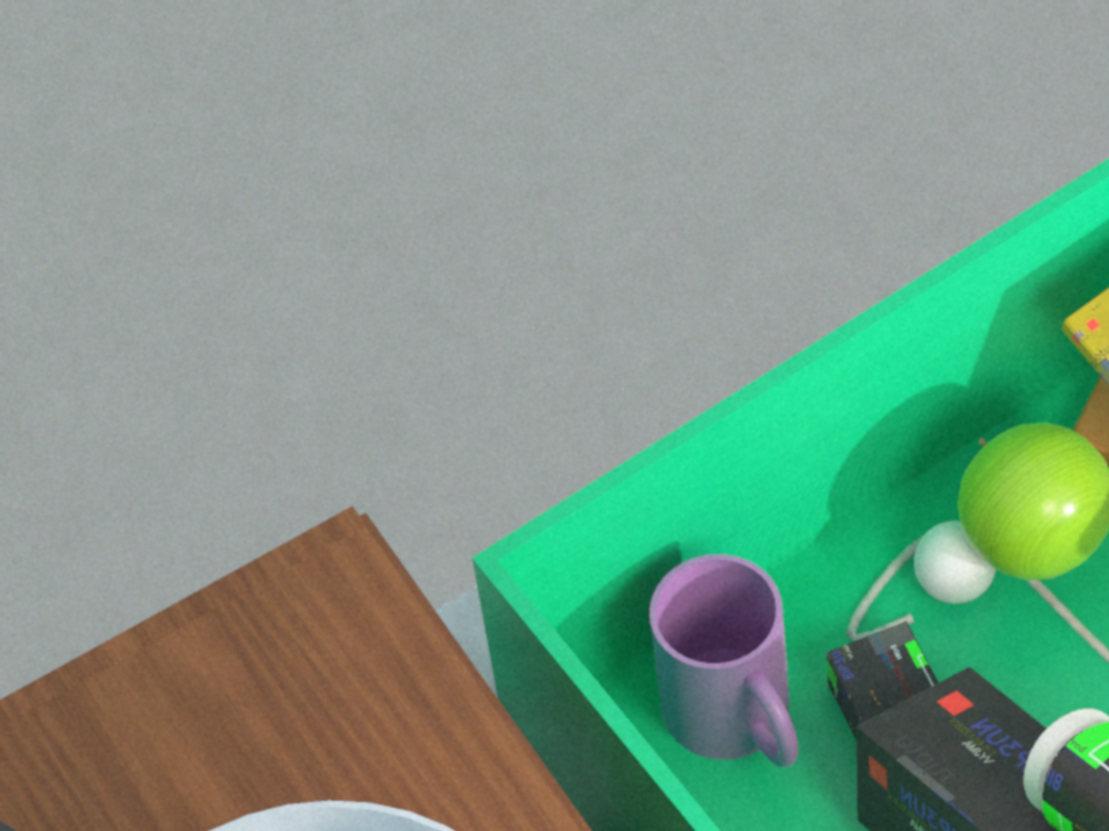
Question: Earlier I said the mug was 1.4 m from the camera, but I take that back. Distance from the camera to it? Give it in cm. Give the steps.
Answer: Physical size: about 6.4 cm
Endpoints: (657, 671), (784, 657)
Size in the image = sqrt((784 - 657)^2 + (671 - 657)^2) = 128 px
Focal length: about 4730 px
Distance = focal length * physical size / size in the image = 4730 * 6.4 / 128 = 236.5 cm
